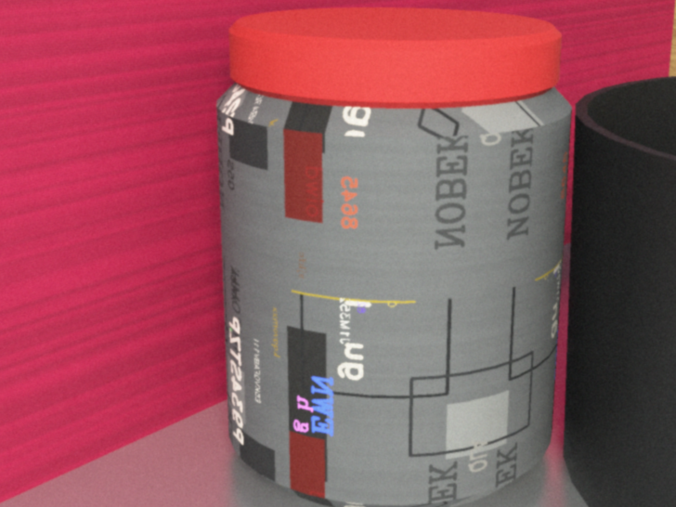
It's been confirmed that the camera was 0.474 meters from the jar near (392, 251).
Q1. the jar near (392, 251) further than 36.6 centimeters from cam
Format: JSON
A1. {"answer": true}

